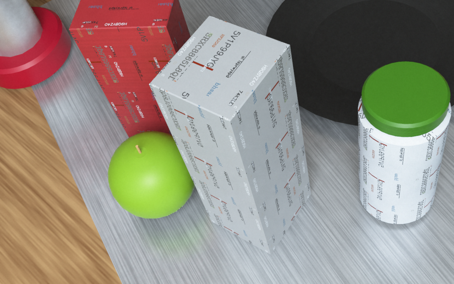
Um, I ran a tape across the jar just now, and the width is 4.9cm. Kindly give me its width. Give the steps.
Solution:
Actual size ≈ 4.9 cm (given)
No estimate is needed, so the answer is 4.9 cm.
